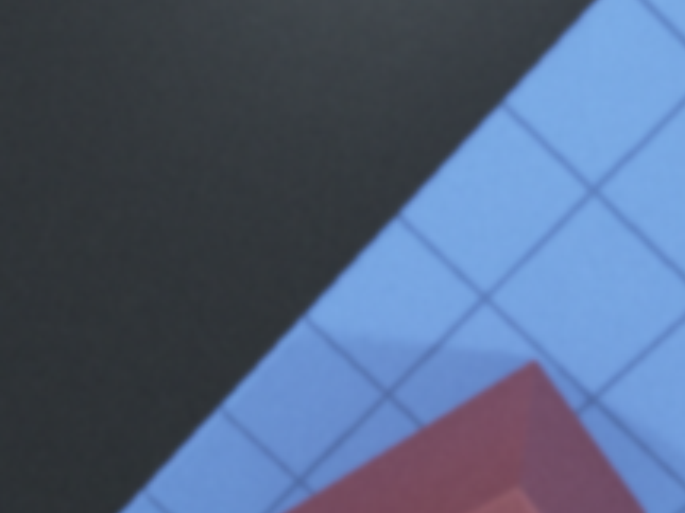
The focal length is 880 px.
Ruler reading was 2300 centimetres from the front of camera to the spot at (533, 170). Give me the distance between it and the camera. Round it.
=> 2300 centimetres can't be right. It looks like about 22 centimetres.
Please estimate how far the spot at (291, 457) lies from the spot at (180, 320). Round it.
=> The distance is about 77 centimetres.
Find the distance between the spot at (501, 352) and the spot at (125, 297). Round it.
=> 84 centimetres
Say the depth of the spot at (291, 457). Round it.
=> Looks like 26 centimetres.
